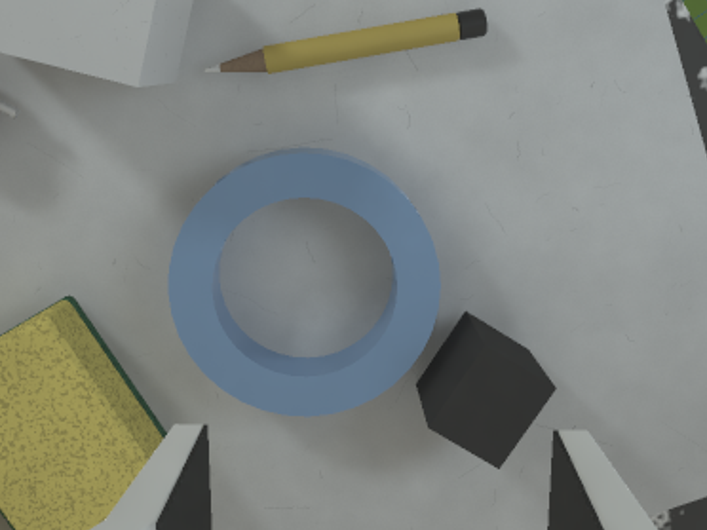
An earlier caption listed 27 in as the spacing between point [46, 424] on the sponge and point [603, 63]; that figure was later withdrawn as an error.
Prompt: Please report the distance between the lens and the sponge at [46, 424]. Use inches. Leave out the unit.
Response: 13.8

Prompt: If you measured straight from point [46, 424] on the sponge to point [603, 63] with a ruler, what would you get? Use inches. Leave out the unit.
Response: 10.8

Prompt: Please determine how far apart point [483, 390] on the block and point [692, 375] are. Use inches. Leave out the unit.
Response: 4.6

